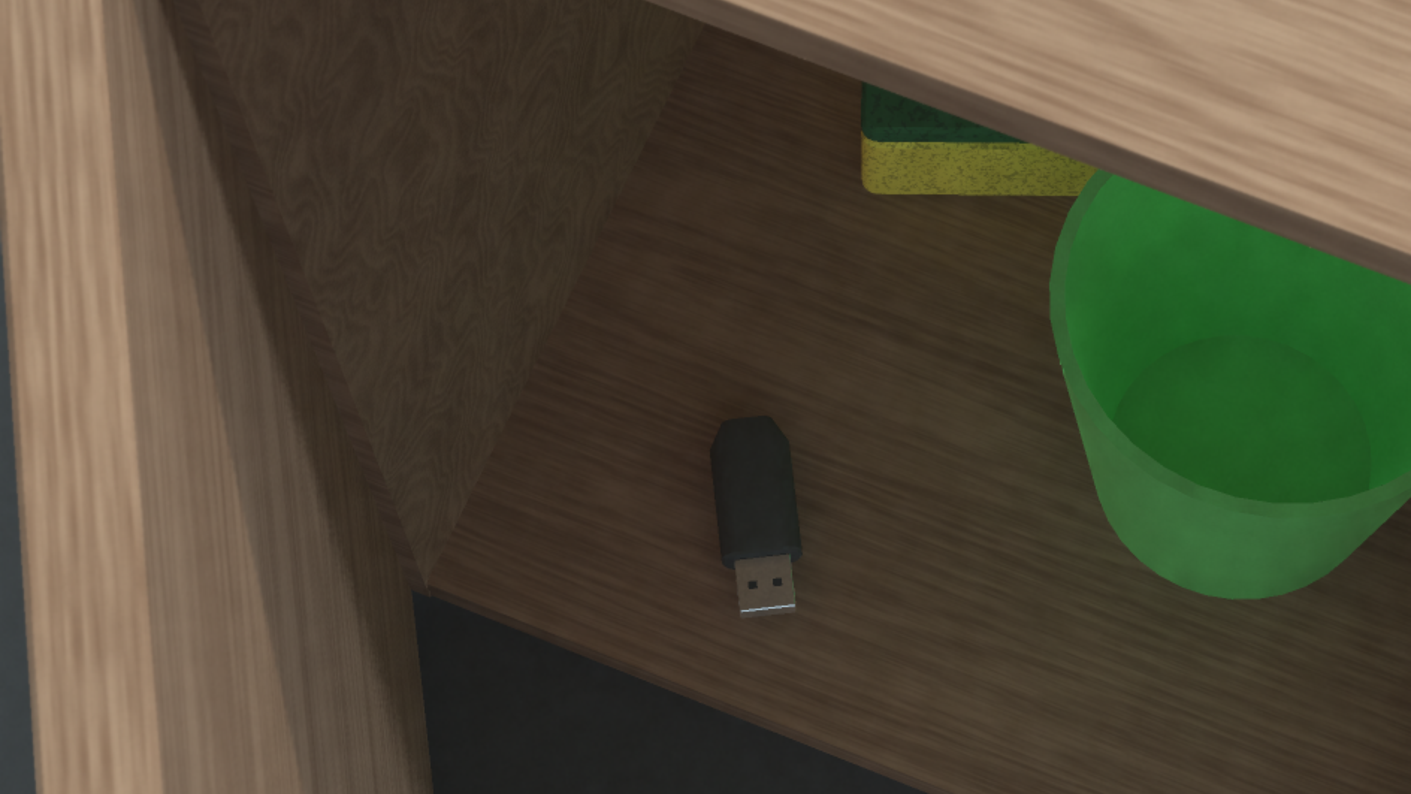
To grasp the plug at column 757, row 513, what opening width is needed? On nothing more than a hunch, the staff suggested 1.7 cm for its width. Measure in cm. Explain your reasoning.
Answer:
Distance from the camera ~ 68.9 cm
Endpoints: (718, 520), (797, 511)
Span in the image = sqrt((797 - 718)**2 + (520 - 511)**2) = 80 px
Focal length ~ 3220 px
True span = distance from the camera * span in the image / focal length = 68.9 * 80 / 3220 = 1.7 cm
